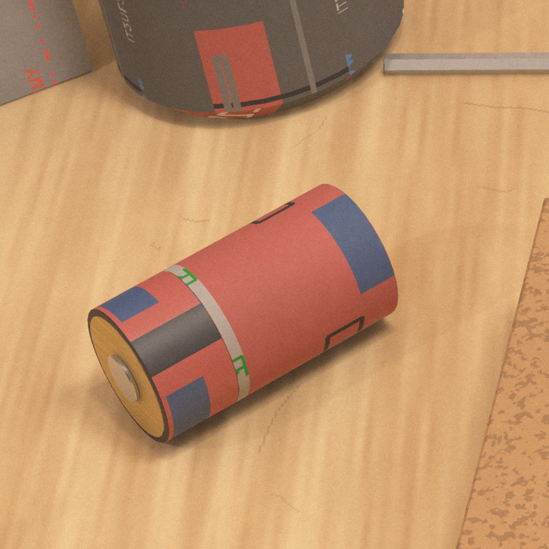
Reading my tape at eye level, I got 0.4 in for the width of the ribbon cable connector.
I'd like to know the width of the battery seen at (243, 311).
Approximately 1.3 in.
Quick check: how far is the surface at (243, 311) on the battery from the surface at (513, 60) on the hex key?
Approximately 5.2 in.
